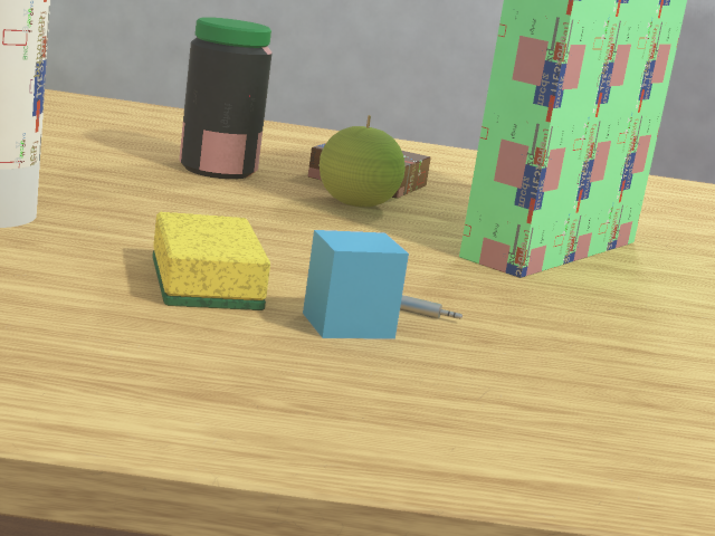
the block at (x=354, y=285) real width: 57 millimetres
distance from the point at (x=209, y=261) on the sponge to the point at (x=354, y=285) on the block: 86 millimetres
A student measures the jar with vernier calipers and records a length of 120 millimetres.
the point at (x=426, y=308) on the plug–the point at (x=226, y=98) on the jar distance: 303 millimetres
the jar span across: 60 millimetres
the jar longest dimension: 120 millimetres
